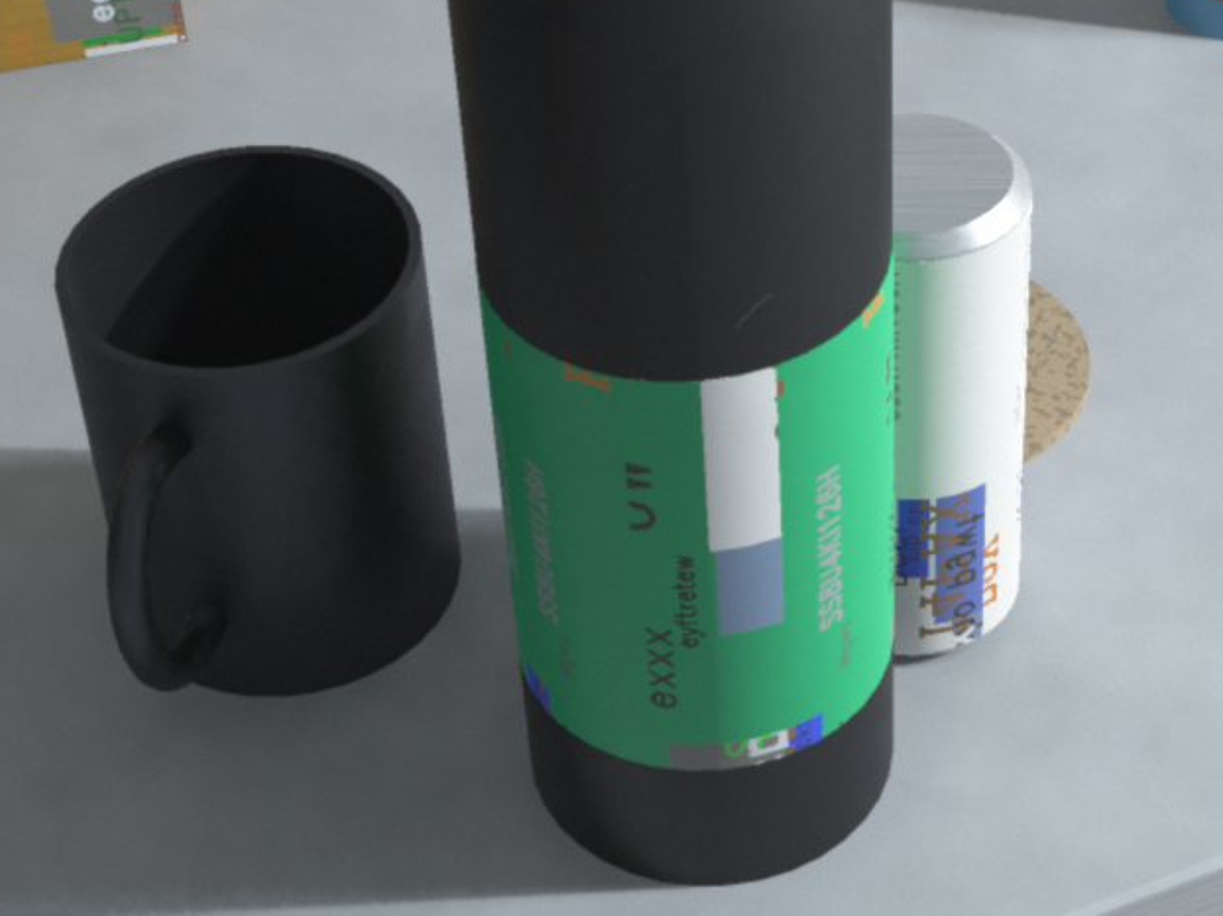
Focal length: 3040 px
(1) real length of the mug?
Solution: Somewhere around 13.7 centimetres.
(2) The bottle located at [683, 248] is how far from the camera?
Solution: I'd say 58.6 centimetres.
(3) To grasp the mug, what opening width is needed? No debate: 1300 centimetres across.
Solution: 1300 centimetres can't be right. It looks like about 8.5 centimetres.
